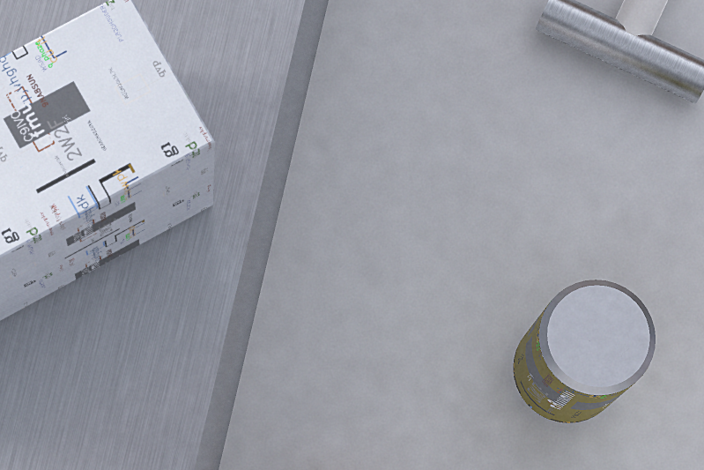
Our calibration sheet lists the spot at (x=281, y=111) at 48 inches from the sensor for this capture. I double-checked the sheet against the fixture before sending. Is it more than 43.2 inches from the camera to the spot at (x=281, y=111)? Yes.
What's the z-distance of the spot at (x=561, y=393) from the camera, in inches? About 65.6 inches.
